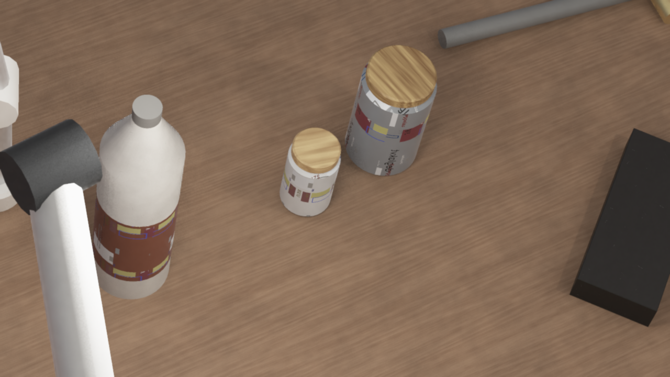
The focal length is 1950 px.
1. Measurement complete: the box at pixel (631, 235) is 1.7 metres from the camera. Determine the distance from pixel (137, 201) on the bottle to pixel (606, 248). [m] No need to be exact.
0.4
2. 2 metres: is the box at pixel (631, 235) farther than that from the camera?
no
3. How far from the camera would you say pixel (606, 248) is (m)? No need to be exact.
1.7
